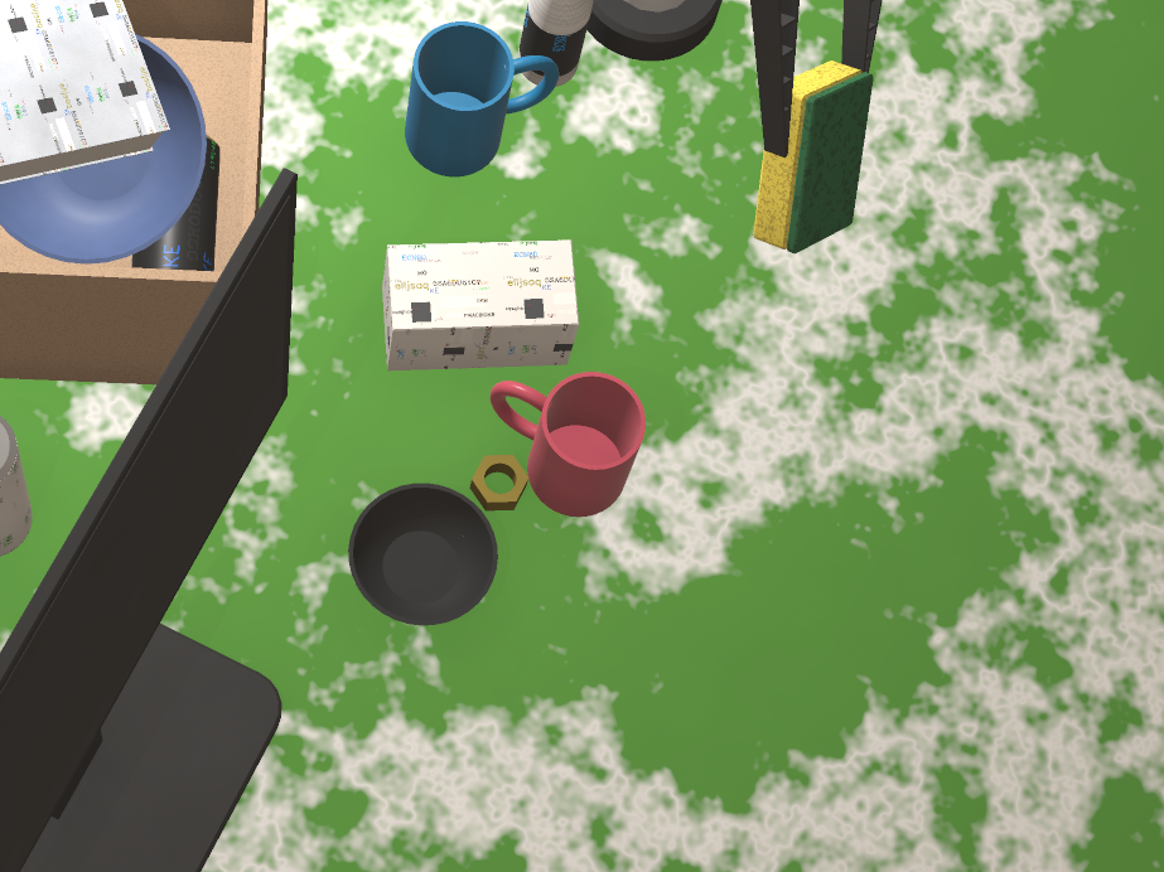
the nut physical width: 0.04 m
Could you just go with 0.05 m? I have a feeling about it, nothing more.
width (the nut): 0.04 m
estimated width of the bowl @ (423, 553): 0.09 m
